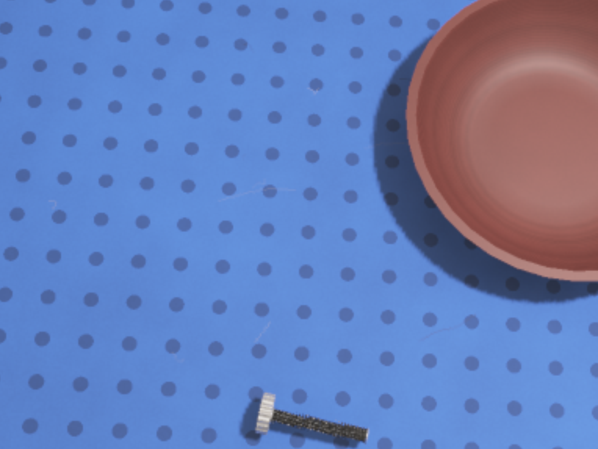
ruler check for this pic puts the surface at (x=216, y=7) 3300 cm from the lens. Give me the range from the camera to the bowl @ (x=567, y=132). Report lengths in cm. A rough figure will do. 29 cm.
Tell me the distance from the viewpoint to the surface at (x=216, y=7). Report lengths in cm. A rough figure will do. That 3300 cm doesn't fit this picture. I'd estimate 31 cm.
